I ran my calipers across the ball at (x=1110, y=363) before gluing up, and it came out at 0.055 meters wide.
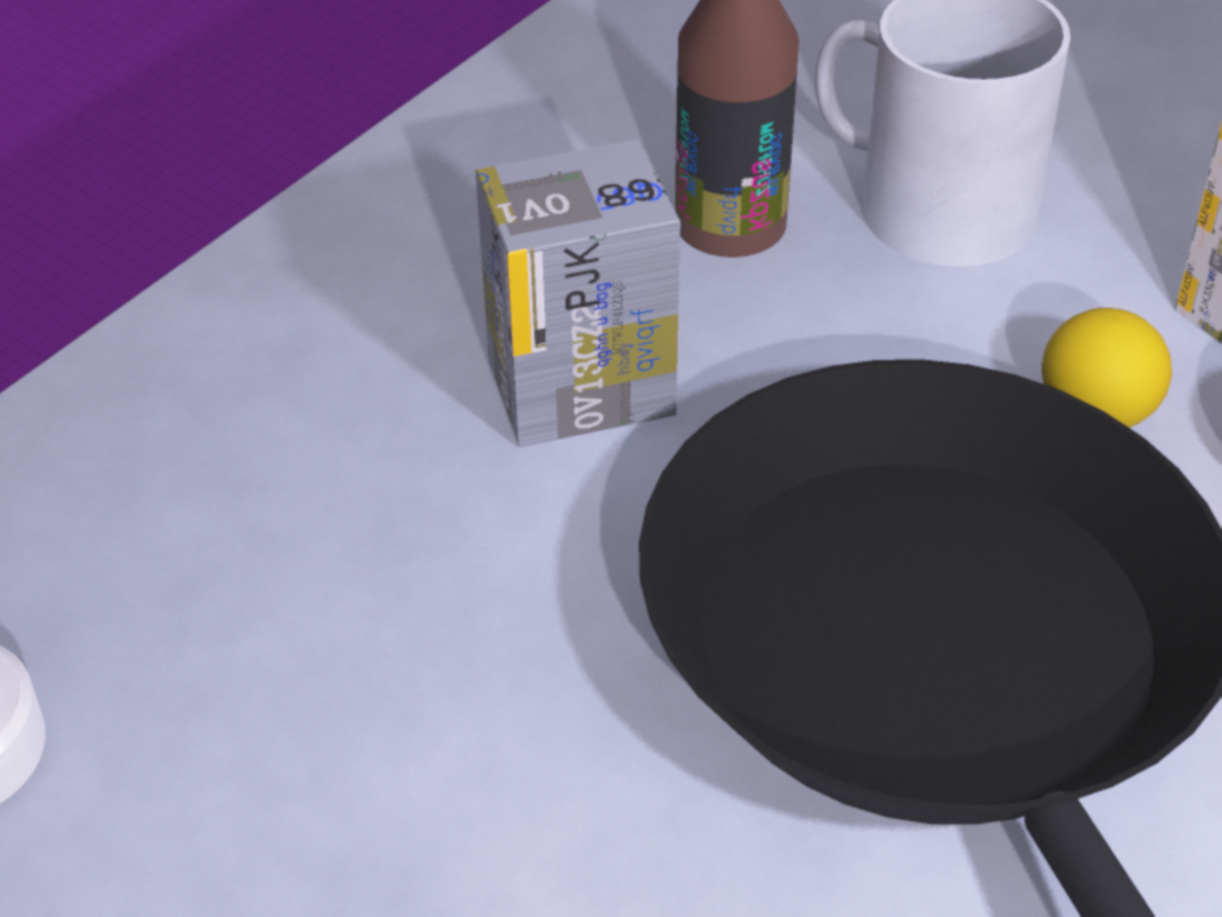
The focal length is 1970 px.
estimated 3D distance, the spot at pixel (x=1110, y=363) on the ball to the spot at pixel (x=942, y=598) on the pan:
0.135 meters
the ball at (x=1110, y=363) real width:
0.055 meters
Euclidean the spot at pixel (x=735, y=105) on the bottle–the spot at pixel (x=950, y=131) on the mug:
0.104 meters
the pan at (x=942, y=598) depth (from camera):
0.848 meters
